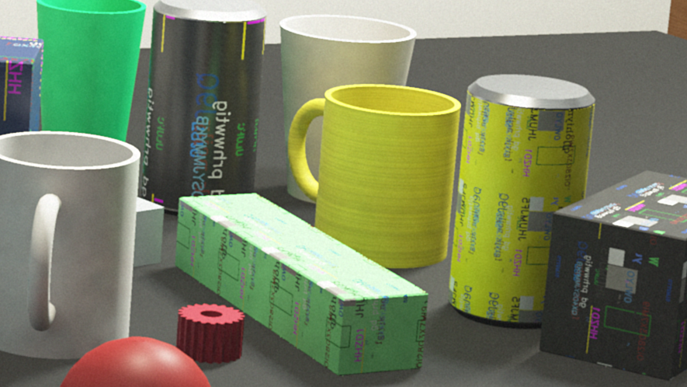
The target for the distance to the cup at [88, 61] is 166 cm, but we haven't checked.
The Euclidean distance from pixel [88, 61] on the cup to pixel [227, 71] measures 10 cm.
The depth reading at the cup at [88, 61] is 153 cm.
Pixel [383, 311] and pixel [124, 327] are 13 cm apart.
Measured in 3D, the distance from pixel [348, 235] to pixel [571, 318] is 18 cm.
